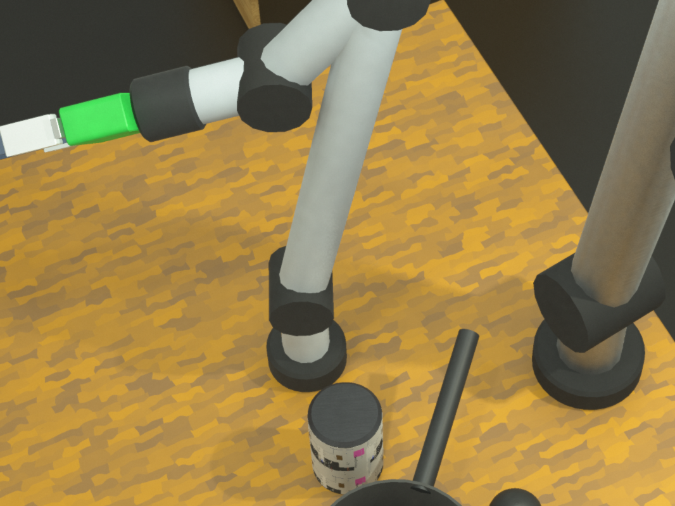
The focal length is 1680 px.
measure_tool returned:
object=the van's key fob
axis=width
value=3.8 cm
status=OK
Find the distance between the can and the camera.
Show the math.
Actual size ~ 7.3 cm
Endpoints: (309, 441), (382, 434)
Size in pixels = sqrt((382 - 309)**2 + (441 - 434)**2) = 73 px
Distance from the camera = focal length * actual size / size in pixels = 1680 * 7.3 / 73 = 168.0 cm
